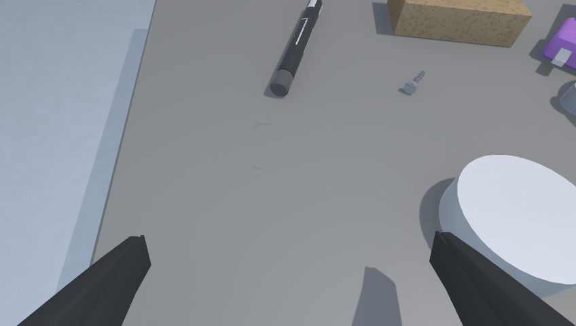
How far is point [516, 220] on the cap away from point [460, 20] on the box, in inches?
6 inches

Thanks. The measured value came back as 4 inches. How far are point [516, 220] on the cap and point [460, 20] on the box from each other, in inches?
4 inches

